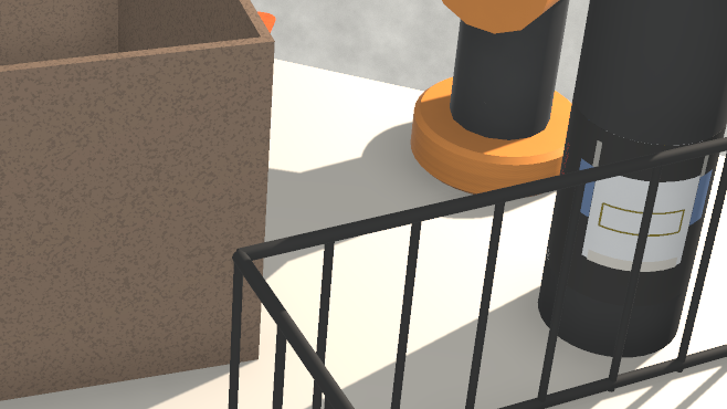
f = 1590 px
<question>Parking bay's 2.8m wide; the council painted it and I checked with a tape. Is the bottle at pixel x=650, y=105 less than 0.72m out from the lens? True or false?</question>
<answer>false</answer>
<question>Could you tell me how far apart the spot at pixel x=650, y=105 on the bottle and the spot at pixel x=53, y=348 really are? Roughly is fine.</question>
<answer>~0.36m</answer>
